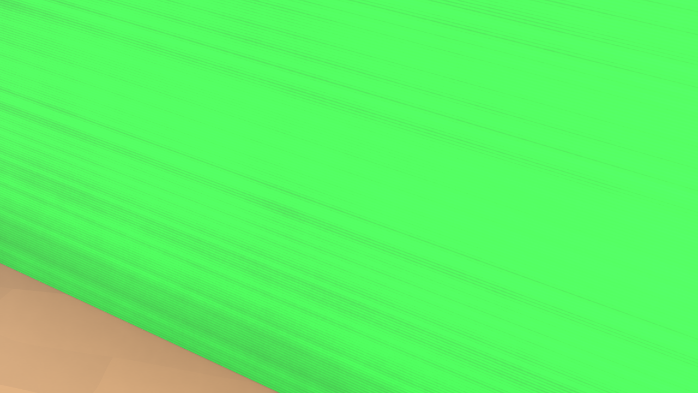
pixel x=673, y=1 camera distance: 30.9 cm
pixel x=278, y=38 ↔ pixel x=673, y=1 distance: 10.2 cm
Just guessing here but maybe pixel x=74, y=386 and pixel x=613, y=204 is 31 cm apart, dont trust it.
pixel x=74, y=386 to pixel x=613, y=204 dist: 14.7 cm
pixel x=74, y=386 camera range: 41.1 cm
